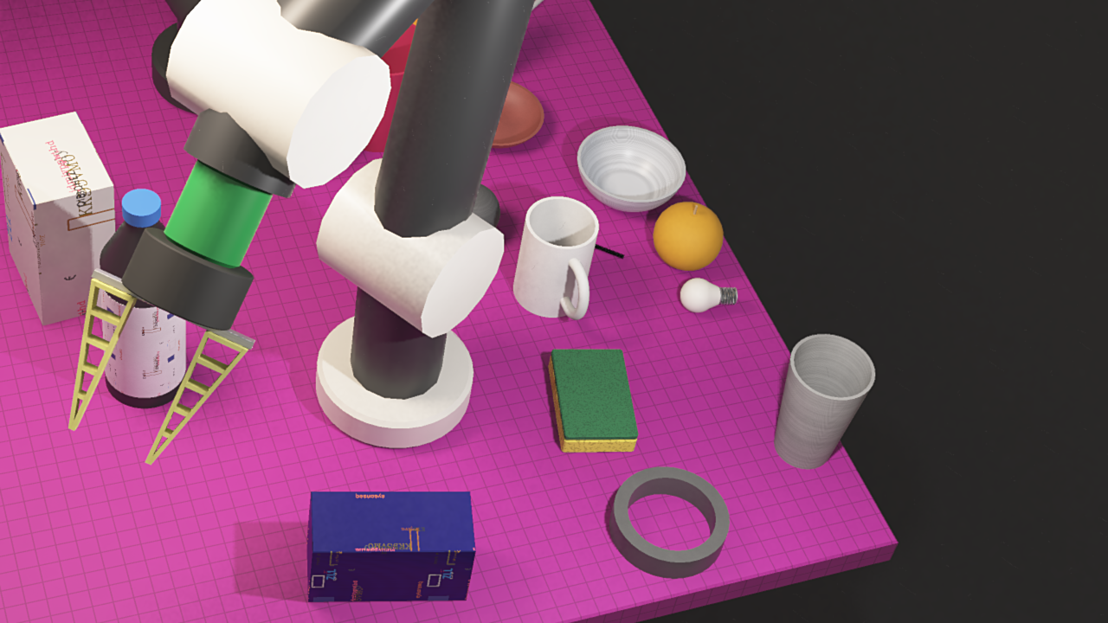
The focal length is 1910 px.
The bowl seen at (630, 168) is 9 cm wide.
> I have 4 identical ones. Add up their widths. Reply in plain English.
That comes to 36 cm.
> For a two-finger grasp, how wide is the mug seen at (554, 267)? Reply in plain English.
6 cm wide.
